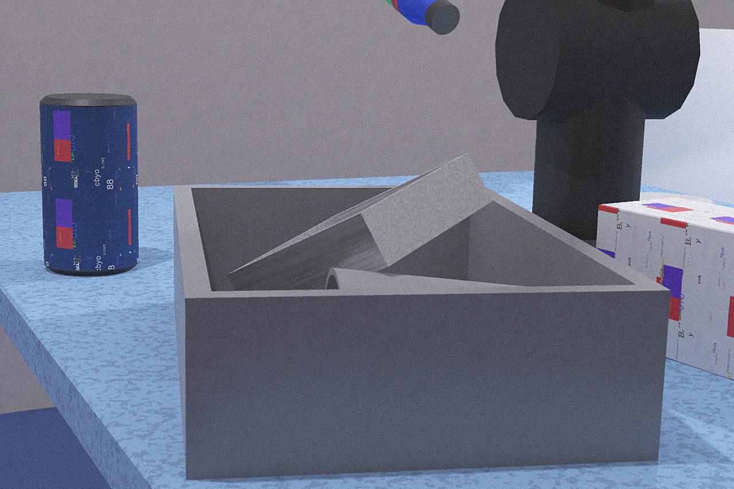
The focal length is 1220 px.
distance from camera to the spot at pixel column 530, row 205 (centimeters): 120
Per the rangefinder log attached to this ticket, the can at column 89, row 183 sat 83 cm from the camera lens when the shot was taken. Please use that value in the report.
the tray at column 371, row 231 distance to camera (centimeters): 55
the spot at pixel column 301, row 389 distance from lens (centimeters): 49
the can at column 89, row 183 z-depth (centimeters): 83
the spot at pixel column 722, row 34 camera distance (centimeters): 124
